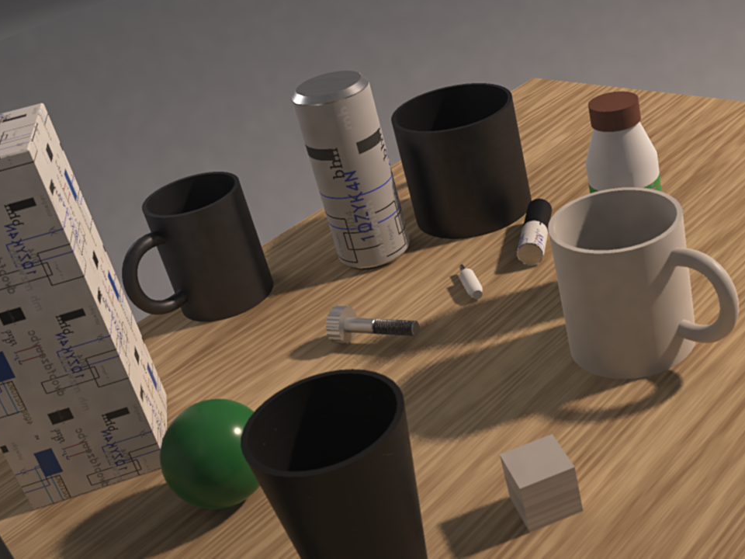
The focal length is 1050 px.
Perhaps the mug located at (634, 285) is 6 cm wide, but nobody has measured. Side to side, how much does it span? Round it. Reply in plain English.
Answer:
The width of the mug located at (634, 285) is 9 cm.
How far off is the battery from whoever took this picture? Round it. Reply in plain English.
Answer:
Seen from the camera, the battery lies at a depth of 72 cm.
